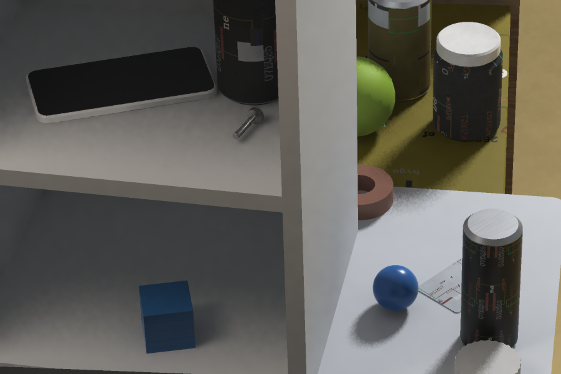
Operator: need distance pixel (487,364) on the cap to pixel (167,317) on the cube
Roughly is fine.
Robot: 0.3 m
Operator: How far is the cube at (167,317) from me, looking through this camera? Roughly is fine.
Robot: 2.1 m
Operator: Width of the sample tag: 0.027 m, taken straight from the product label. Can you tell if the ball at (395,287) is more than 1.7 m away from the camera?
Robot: Yep
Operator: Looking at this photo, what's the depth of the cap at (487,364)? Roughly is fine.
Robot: 2.1 m
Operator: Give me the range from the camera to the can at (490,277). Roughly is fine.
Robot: 2.1 m
